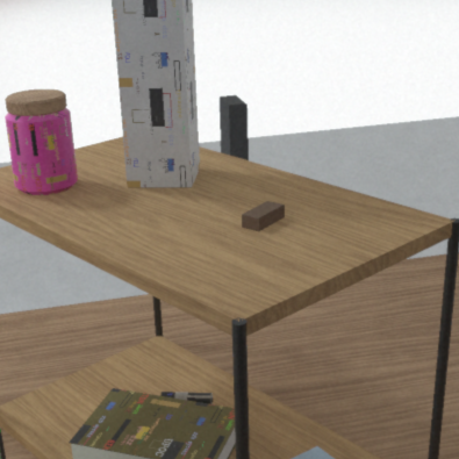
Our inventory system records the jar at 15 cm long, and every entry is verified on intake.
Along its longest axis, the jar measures 15 cm.
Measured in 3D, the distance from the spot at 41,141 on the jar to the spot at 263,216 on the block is 35 cm.
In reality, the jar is 9 cm wide.
